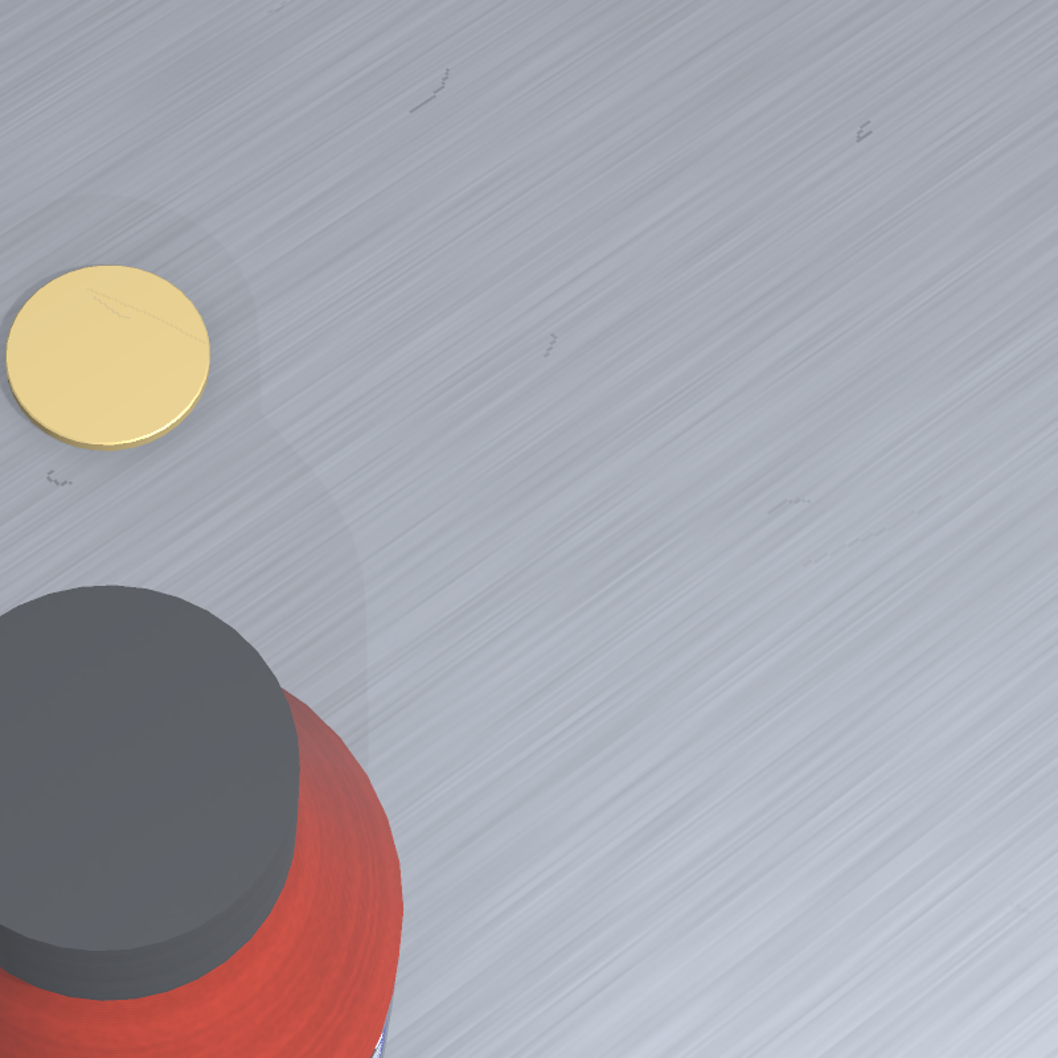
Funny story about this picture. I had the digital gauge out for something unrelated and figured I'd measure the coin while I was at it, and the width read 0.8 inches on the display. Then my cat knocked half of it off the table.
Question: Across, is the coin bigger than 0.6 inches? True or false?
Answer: True.

